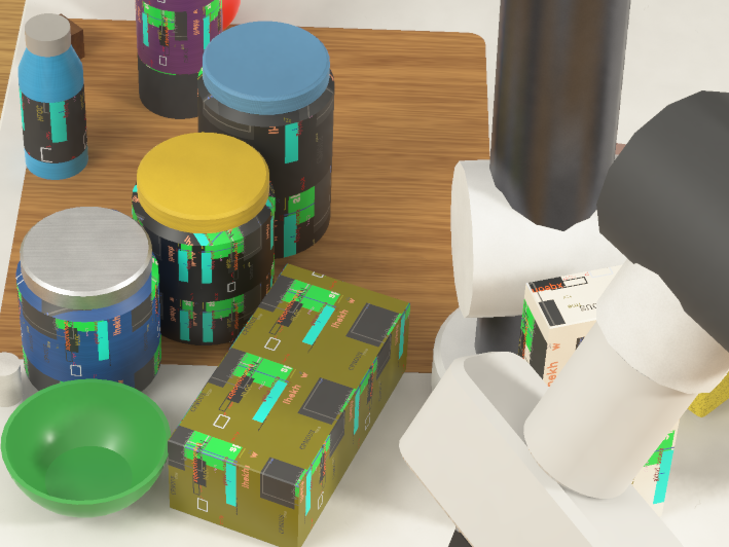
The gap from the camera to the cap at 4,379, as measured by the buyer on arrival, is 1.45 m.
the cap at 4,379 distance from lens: 1.45 m
